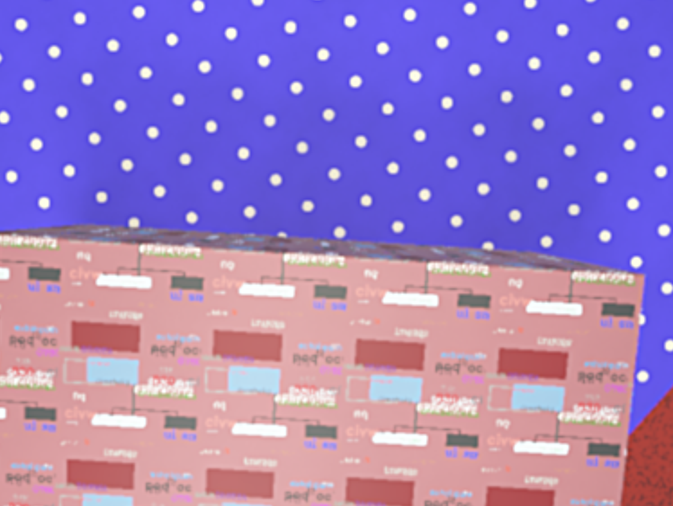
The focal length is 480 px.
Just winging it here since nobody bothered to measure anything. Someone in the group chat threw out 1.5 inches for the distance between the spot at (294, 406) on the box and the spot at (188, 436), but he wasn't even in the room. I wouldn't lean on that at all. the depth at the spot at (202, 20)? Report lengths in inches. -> 9.8
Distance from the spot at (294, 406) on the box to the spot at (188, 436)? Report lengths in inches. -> 1.6
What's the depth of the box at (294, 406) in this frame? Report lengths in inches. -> 7.1
